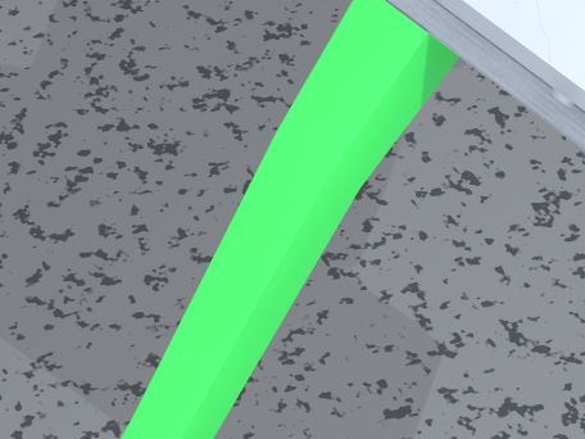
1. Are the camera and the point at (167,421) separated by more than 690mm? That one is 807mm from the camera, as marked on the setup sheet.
yes
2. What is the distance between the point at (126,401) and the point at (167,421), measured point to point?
I get 272mm.
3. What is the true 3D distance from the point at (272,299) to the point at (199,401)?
It comes to 32mm.
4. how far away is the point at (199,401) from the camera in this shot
Depth: 804mm.
